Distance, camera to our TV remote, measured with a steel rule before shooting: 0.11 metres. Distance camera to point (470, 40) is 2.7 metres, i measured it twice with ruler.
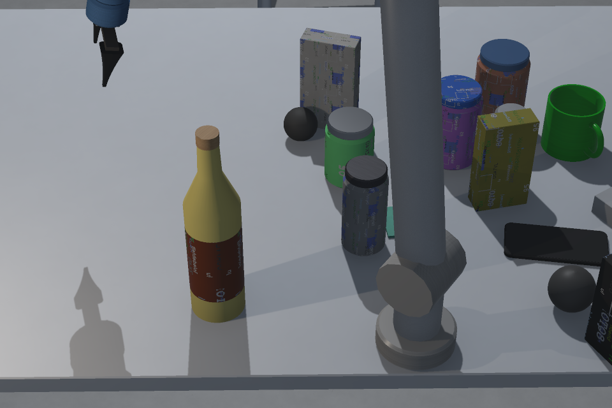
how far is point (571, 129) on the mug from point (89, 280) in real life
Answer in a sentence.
I get 0.98 metres.
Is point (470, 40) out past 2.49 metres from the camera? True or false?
true
